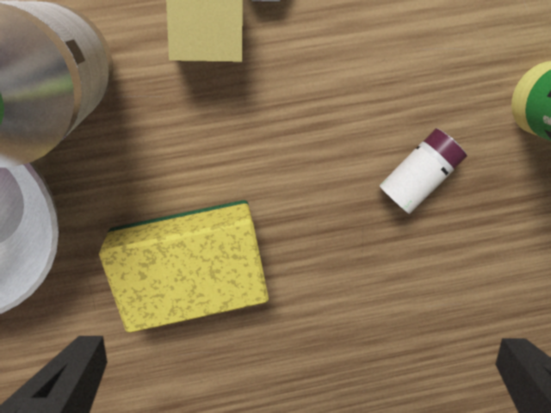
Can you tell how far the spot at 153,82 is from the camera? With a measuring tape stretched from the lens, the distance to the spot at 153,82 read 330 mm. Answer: 330 mm
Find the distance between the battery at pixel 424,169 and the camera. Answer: 349 mm
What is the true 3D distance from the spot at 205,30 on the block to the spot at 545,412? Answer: 252 mm
